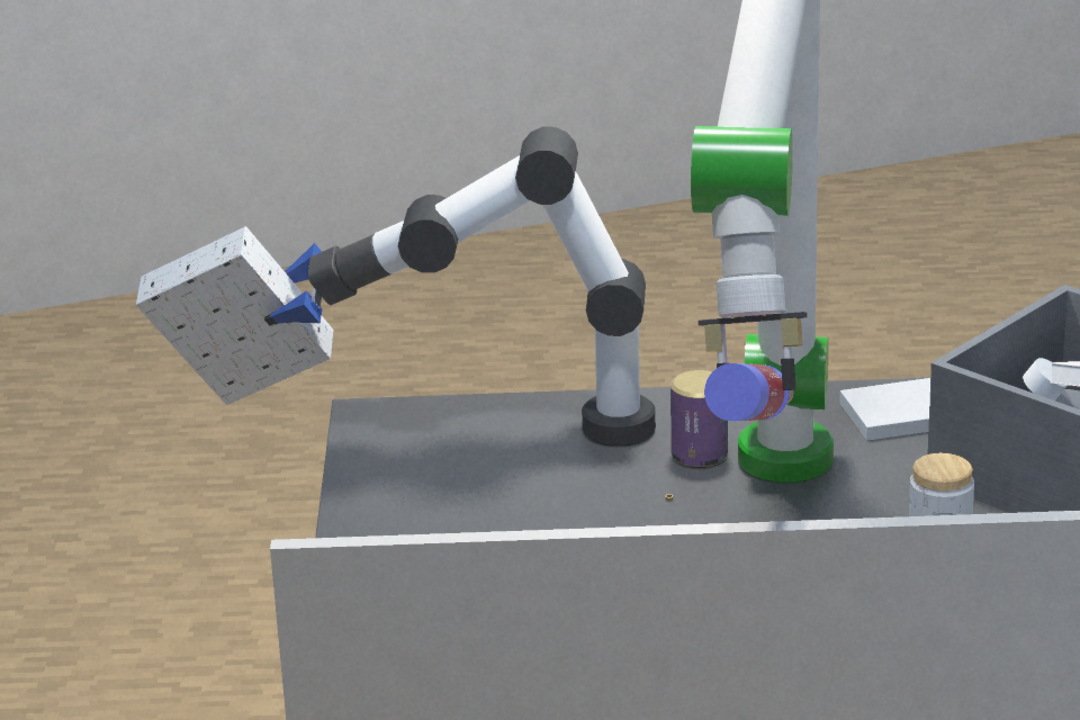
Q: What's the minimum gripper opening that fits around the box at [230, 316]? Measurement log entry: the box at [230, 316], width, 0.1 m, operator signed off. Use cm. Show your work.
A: Actual size ≈ 10.0 cm, as given
There's nothing to calculate: the width is 10.0 cm.
